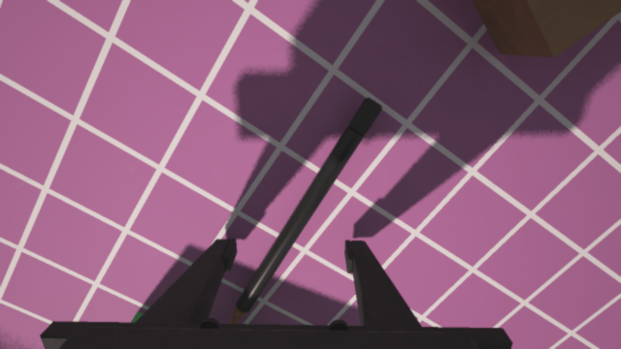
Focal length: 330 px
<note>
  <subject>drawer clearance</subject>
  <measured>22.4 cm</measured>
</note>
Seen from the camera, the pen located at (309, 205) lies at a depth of 13.7 cm.
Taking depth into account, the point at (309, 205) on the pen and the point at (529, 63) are 10 cm apart.
